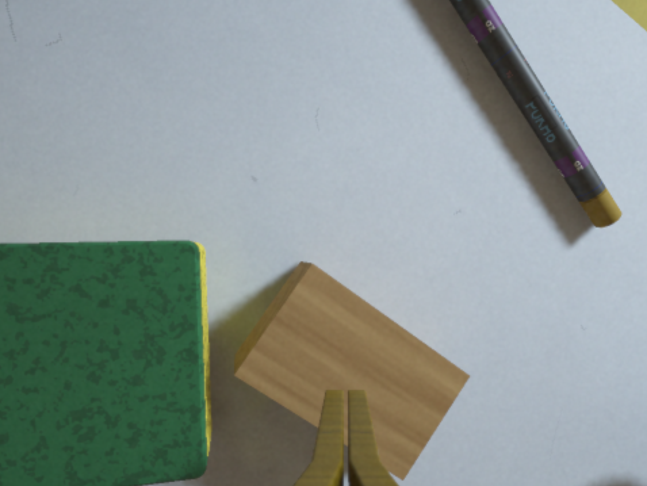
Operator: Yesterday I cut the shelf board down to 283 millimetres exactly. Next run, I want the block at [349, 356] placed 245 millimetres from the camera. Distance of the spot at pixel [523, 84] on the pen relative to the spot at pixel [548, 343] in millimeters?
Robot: The distance is about 103 millimetres.
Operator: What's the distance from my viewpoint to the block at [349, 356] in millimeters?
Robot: Maybe 140 millimetres.
